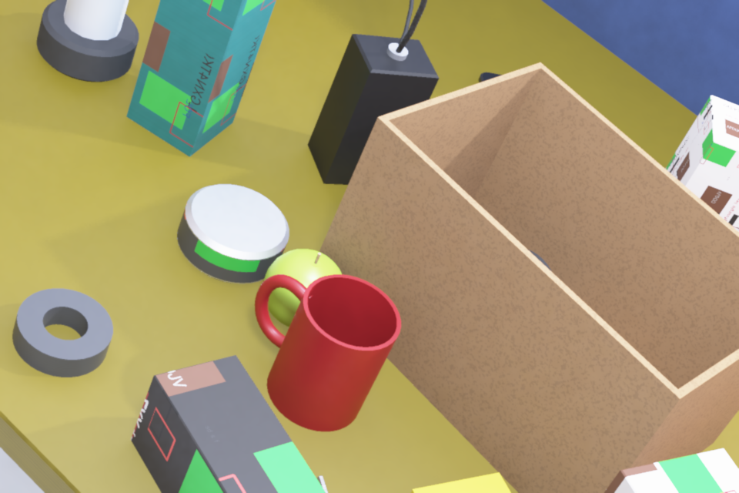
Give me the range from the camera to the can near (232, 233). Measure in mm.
Depth: 1116 mm.

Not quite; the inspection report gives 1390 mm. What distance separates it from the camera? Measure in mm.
No need to estimate: it's 1390 mm.

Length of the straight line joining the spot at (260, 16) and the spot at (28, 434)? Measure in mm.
508 mm

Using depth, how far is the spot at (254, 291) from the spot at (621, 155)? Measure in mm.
391 mm

